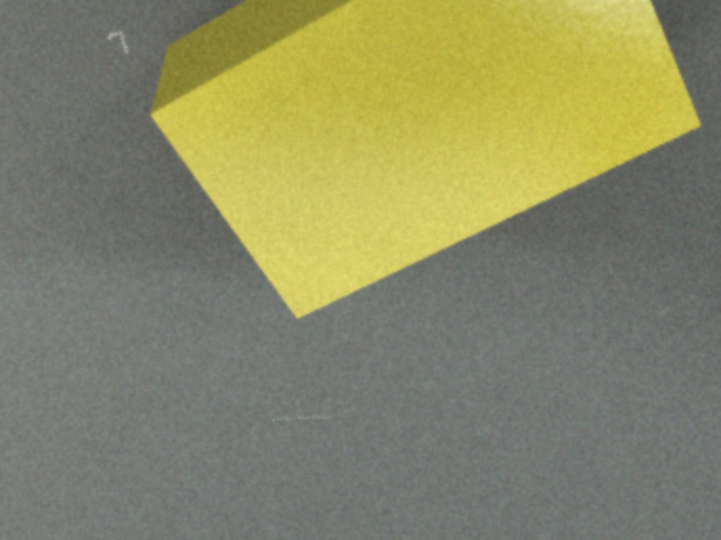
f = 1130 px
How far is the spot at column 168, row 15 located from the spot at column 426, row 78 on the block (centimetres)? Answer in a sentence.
The vector from the spot at column 426, row 78 on the block to the spot at column 168, row 15 has a length of 4.2 centimetres.
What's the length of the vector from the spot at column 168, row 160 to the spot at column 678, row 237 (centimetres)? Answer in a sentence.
The distance from the spot at column 168, row 160 to the spot at column 678, row 237 is 8.3 centimetres.
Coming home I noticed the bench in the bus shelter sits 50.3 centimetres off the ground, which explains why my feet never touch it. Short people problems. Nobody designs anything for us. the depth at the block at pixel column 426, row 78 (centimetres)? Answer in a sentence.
The distance between the lens and the block at pixel column 426, row 78 is 14.5 centimetres.
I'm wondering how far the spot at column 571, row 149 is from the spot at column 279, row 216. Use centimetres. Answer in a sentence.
Between the spot at column 279, row 216 and the spot at column 571, row 149, the distance is 4 centimetres.
